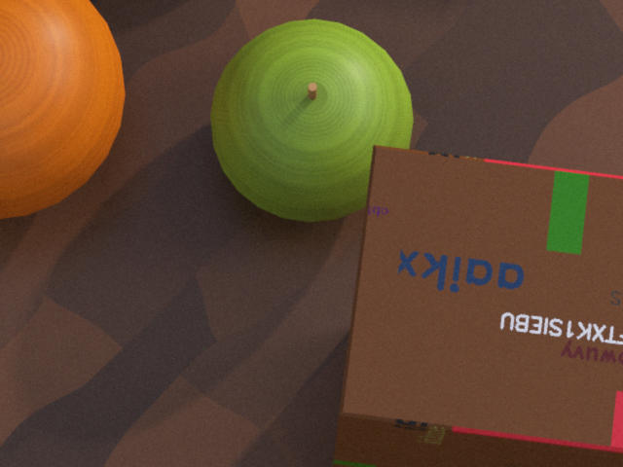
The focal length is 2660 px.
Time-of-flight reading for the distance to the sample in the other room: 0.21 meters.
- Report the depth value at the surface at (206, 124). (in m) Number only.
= 0.834
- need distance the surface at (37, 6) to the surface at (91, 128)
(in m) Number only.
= 0.039
